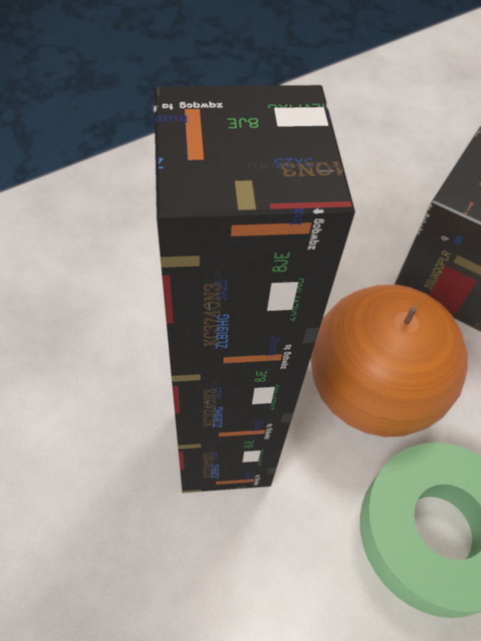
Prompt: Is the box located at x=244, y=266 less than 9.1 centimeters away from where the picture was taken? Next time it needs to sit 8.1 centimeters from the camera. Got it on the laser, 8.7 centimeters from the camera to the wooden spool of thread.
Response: No

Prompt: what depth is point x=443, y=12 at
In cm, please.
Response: Somewhere near 202.3 centimeters.

